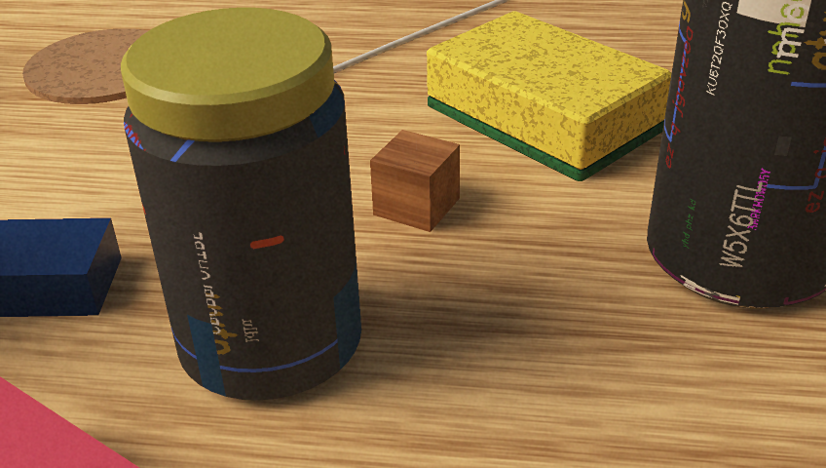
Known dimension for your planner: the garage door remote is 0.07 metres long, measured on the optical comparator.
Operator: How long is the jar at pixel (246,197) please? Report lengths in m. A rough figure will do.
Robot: 0.13
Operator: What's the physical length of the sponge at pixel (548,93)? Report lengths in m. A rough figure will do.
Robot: 0.12
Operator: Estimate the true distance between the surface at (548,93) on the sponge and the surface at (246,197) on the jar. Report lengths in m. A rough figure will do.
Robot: 0.2
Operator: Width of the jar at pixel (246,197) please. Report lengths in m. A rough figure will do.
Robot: 0.07
